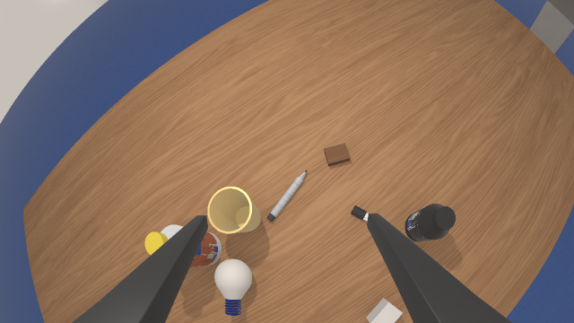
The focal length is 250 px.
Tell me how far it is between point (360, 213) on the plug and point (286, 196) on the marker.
Approx. 12 centimeters
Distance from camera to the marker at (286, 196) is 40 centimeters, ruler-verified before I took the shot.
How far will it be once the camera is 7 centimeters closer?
33 centimeters
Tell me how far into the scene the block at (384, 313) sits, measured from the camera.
Approx. 28.8 centimeters
